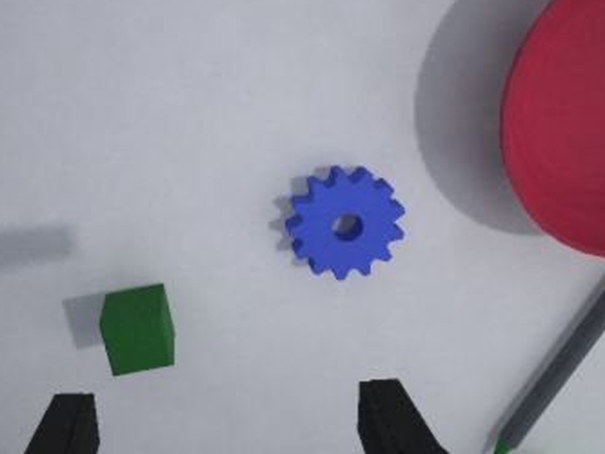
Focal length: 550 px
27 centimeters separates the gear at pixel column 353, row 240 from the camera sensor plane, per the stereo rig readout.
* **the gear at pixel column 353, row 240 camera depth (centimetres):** 27
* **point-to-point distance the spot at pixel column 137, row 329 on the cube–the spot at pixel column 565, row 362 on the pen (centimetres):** 23
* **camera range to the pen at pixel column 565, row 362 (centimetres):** 33
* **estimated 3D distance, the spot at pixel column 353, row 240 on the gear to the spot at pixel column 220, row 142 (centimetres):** 8
